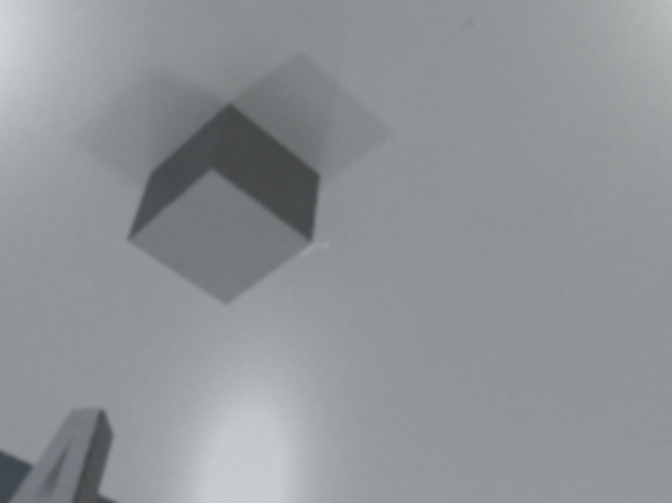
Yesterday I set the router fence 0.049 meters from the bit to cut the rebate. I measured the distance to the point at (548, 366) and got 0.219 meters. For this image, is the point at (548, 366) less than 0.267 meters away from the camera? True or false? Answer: true
